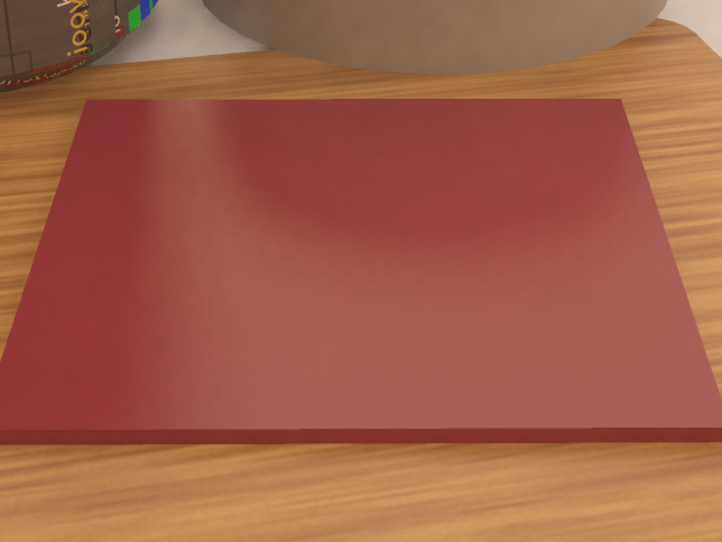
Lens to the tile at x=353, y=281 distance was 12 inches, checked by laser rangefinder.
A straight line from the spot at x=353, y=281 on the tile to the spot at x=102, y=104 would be 4 inches long.
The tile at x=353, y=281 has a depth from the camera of 12 inches.
